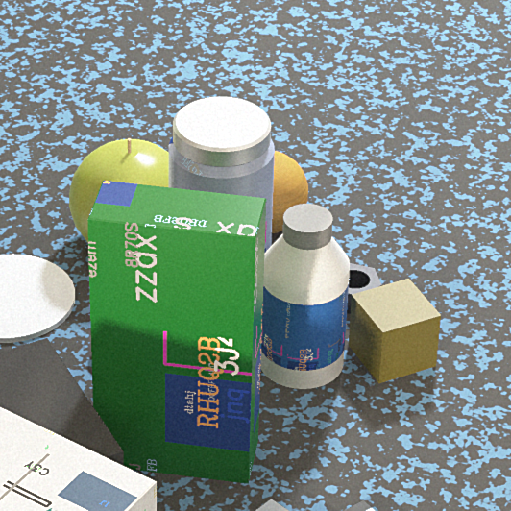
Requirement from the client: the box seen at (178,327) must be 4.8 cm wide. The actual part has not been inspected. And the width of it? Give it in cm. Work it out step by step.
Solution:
Distance: about 110.6 cm
Edge pixels: (91, 329), (261, 335)
Span in the image = sqrt((261 - 91)^2 + (335 - 329)^2) = 170 px
Focal length: about 1970 px
Real span = distance * span in the image / focal length = 110.6 * 170 / 1970 = 9.5 cm
